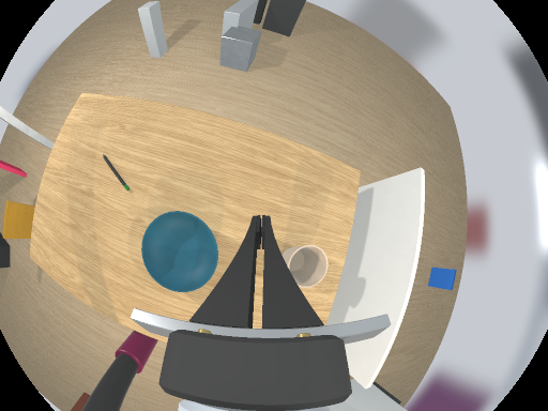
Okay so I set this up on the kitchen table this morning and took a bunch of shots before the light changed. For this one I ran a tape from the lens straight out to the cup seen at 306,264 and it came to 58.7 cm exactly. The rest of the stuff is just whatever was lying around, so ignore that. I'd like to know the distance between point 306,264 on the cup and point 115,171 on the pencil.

about 73.2 cm

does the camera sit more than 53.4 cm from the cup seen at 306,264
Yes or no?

yes

